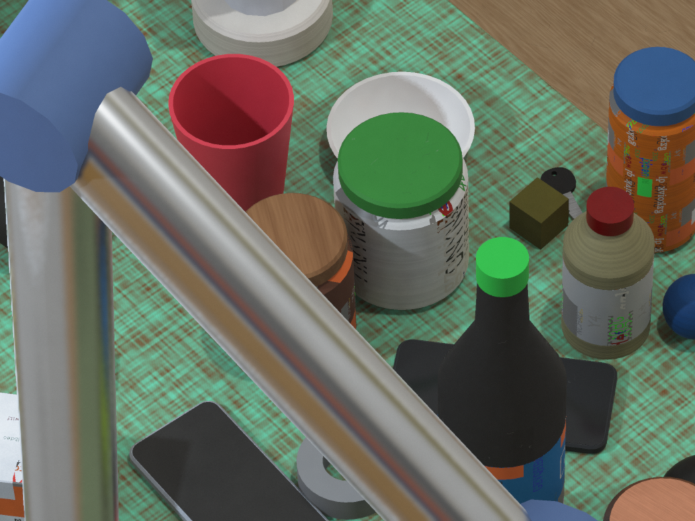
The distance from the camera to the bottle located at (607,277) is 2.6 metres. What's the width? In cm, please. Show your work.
Distance: about 260.0 cm (from the question)
Endpoints: (562, 271), (652, 275)
Size in the image = sqrt((652 - 562)^2 + (275 - 271)^2) = 90 px
Focal length: about 3810 px
Real size = distance * size in the image / focal length = 260.0 * 90 / 3810 = 6.1 cm
